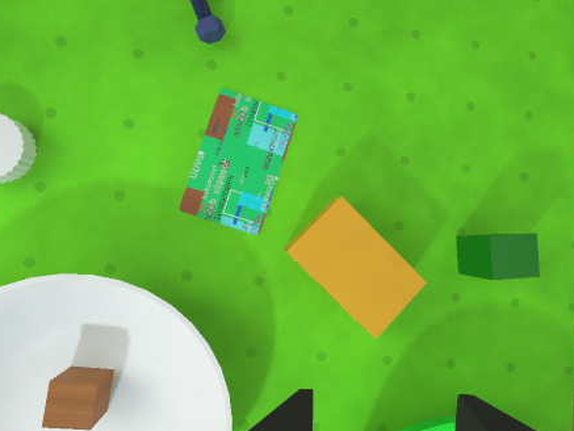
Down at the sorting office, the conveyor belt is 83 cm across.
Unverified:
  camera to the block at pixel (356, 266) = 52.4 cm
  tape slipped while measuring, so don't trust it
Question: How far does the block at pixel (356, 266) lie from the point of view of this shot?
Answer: 23.3 cm.

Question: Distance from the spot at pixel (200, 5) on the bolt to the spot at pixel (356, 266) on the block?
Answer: 19 cm.

